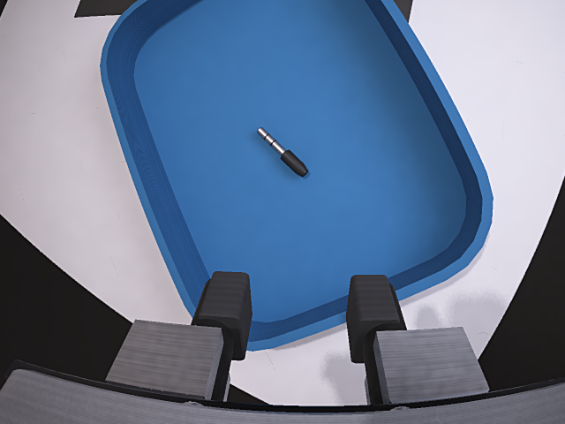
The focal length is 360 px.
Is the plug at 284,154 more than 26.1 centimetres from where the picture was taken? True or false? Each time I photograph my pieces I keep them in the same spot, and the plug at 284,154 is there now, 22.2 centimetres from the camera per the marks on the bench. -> False.
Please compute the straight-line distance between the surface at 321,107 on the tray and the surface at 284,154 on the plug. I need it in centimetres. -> 3.9 centimetres.
